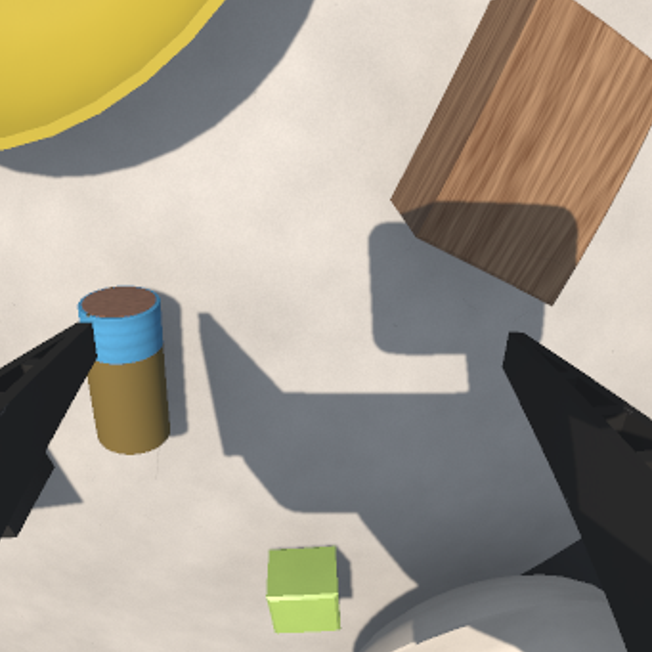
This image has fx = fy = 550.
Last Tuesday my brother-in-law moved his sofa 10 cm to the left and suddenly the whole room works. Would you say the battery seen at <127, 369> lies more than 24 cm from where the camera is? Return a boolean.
false

